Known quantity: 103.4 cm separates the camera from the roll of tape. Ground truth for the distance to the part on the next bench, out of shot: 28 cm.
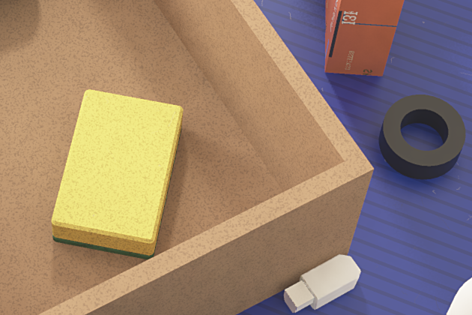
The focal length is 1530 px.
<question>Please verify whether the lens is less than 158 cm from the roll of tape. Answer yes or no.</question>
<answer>yes</answer>
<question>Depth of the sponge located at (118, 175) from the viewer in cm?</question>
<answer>It's 98.8 cm away.</answer>
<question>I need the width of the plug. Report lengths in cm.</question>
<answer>2.2 cm wide.</answer>
